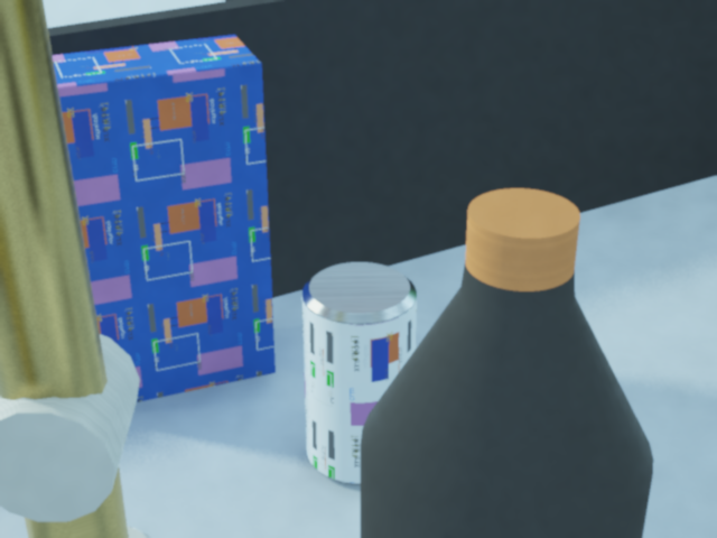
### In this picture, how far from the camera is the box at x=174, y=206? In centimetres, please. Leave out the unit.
68.9

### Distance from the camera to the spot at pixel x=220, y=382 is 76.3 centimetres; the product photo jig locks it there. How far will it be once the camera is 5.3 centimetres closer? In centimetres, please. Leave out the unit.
71

